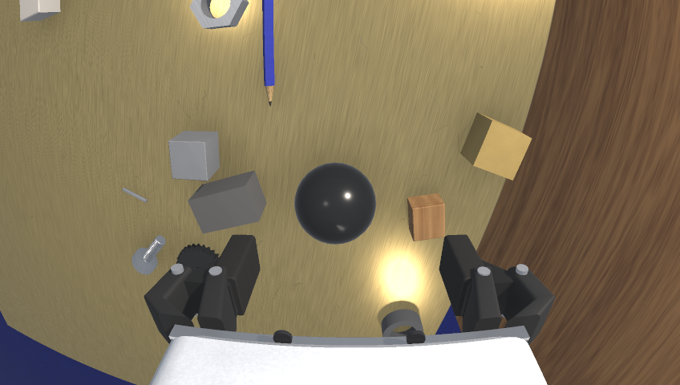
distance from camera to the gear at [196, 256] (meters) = 0.328
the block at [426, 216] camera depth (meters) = 0.293
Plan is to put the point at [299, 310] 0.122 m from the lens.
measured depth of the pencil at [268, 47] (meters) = 0.248
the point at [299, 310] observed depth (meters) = 0.371
